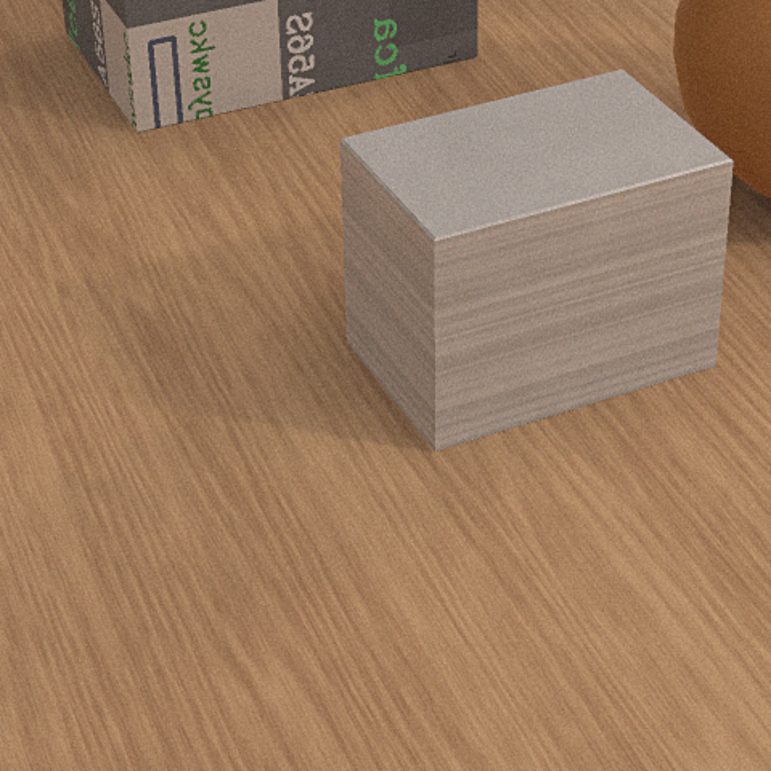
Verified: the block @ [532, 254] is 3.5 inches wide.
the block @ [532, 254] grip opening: 3.5 inches.
